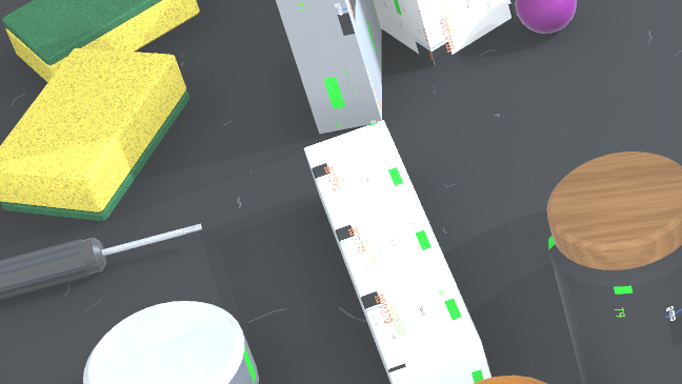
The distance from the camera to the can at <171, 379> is 42.4 inches.
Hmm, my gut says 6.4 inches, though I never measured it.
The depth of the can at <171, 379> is 42.4 inches.
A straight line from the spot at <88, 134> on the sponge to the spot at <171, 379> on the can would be 8.9 inches long.
